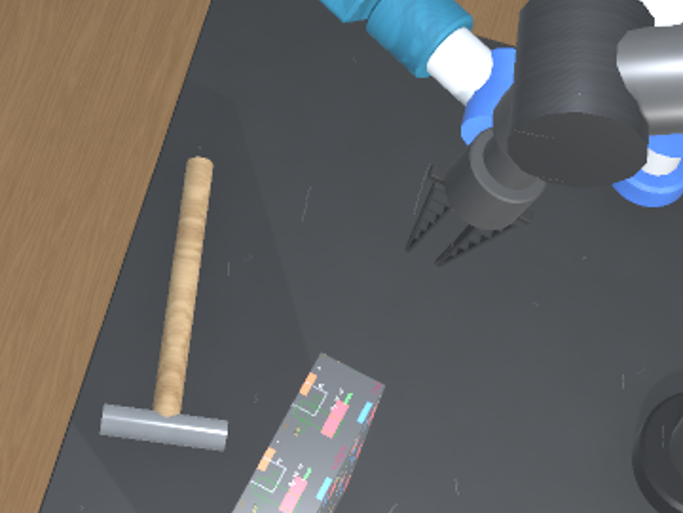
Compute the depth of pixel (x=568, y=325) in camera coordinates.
Maybe 7.1 feet.

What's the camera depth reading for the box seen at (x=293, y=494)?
Roughly 5.9 feet from the viewpoint.

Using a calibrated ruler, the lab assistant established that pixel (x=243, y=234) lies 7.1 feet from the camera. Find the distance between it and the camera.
The camera is 7.1 feet from pixel (x=243, y=234).

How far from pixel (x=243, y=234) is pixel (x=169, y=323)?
0.4 feet

